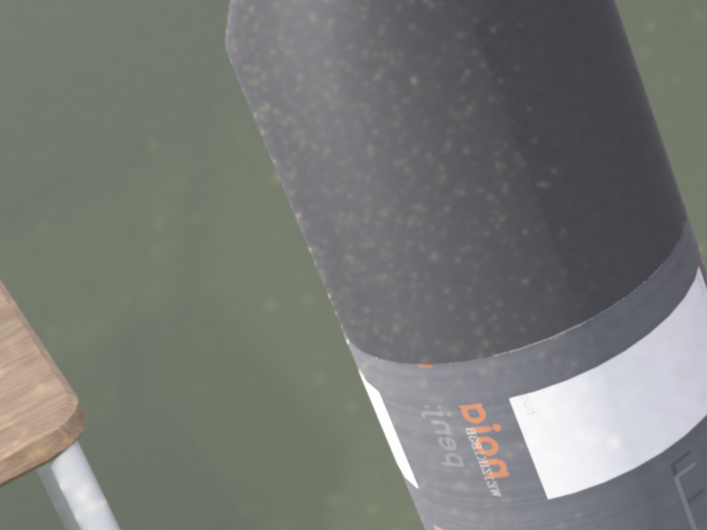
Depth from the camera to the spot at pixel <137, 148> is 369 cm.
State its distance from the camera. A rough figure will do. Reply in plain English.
The distance between the lens and the spot at pixel <137, 148> is 369 cm.

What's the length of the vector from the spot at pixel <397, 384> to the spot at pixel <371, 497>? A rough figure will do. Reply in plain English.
Measured point to point, the spot at pixel <397, 384> and the spot at pixel <371, 497> are 203 cm apart.

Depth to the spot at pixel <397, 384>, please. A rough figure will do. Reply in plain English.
The spot at pixel <397, 384> sits 59 cm from the camera.

